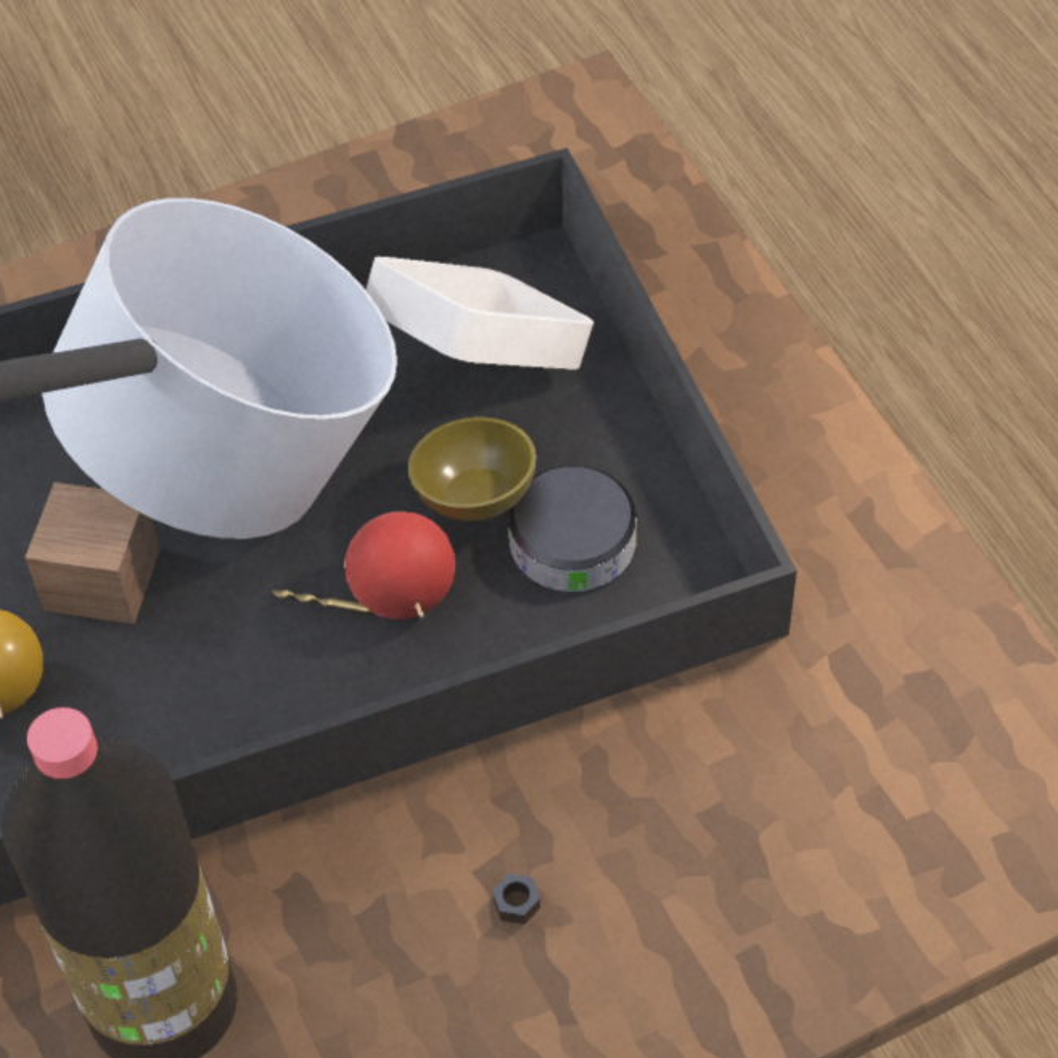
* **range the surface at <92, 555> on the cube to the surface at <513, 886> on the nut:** 0.3 metres
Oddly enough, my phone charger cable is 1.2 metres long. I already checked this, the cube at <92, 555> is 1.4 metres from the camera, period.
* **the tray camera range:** 1.4 metres
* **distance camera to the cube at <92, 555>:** 1.4 metres
